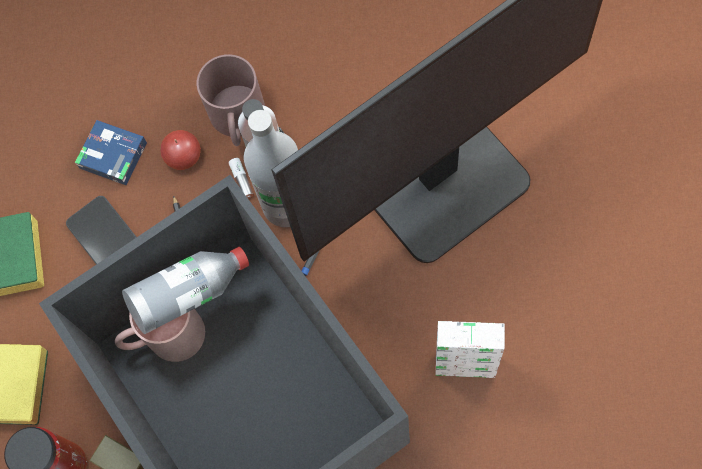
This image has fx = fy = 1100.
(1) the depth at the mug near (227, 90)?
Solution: roughly 175 cm
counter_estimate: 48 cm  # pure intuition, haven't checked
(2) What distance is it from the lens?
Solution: roughly 175 cm
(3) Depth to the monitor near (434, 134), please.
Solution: roughly 145 cm
